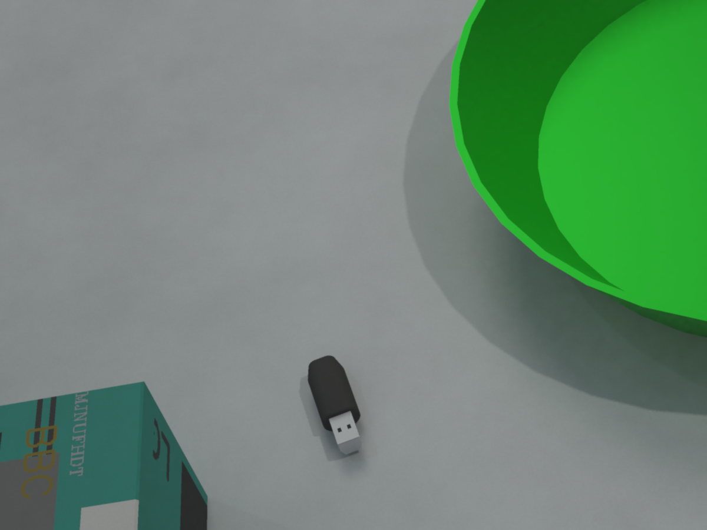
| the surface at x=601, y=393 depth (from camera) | 60 centimeters |
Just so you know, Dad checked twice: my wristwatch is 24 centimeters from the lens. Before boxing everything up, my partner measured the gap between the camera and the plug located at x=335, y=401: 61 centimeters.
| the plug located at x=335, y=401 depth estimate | 61 centimeters |
